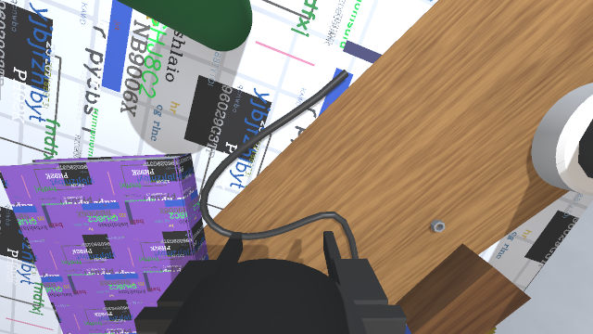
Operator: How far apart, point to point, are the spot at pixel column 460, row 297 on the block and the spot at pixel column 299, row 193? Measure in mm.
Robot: 161
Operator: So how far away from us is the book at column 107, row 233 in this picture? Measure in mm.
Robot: 167
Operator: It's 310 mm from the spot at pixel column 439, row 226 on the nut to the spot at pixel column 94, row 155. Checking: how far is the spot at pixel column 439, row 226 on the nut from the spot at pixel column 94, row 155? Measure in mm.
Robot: 310
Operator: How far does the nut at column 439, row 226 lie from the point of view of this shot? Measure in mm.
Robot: 190
